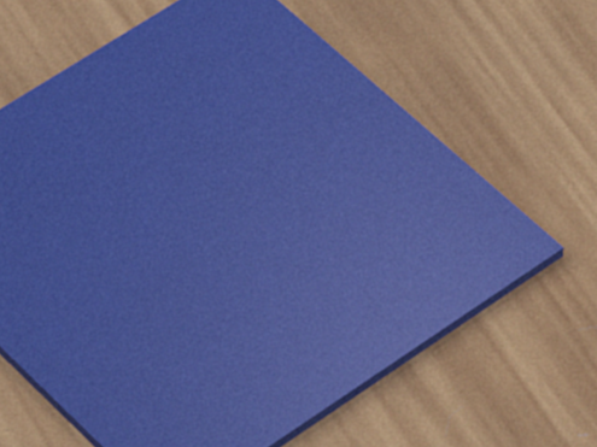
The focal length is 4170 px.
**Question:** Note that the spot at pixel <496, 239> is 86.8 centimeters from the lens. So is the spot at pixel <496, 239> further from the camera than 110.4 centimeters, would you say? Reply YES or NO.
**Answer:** NO

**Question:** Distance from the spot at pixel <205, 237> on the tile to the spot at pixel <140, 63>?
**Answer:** It comes to 5.1 centimeters.

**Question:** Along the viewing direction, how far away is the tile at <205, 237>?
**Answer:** Depth: 86.7 centimeters.

